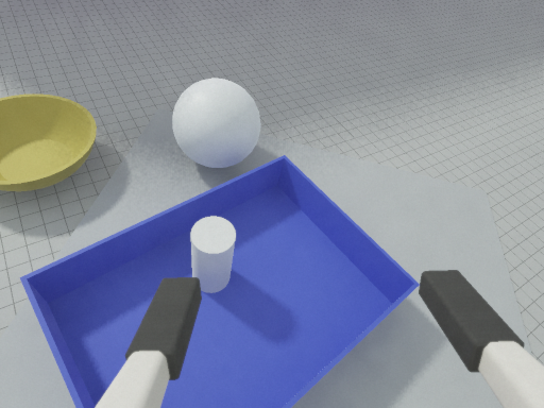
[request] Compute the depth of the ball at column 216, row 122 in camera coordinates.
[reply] about 23.4cm
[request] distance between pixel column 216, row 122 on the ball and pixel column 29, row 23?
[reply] about 29.9cm
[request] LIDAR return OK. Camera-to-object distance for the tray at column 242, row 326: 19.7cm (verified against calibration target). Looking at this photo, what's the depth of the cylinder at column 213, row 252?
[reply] about 17.1cm
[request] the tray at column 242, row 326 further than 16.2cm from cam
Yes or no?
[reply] yes
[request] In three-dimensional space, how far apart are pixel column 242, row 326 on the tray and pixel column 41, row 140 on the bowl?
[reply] about 20.5cm
